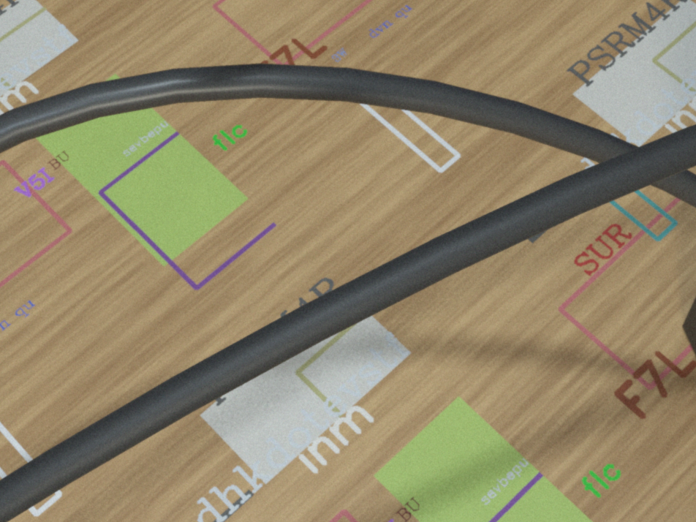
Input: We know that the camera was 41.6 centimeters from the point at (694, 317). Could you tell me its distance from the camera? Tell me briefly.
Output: 41.6 centimeters from the camera.
